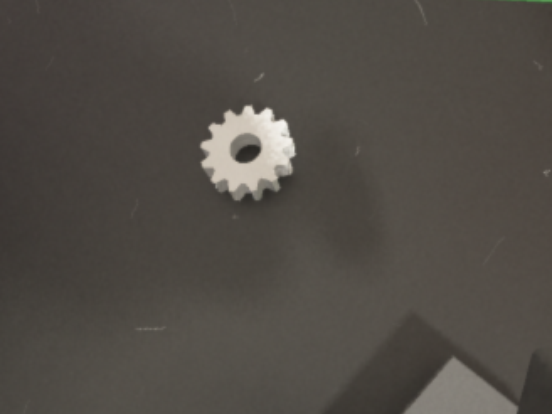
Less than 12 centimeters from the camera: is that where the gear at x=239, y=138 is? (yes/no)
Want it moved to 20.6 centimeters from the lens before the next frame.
no

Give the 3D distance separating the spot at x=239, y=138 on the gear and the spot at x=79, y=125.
roughly 5.8 centimeters

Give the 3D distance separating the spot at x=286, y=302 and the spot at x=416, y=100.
roughly 7.1 centimeters

